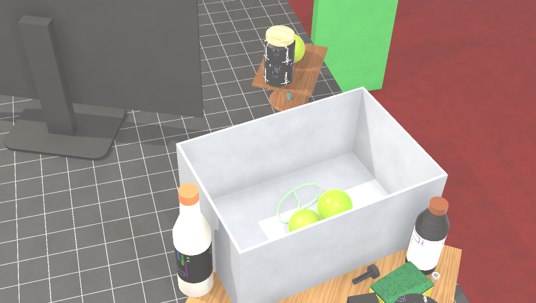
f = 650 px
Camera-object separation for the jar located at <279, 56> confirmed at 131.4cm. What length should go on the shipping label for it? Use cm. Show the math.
Depth = 131.4 cm (your figure)
Opposite edges: (278, 86), (280, 25)
Span in pixels = sqrt((280 - 278)^2 + (86 - 25)^2) = 61 px
True span = depth * span in pixels / focal length = 131.4 * 61 / 650 = 12.3 cm
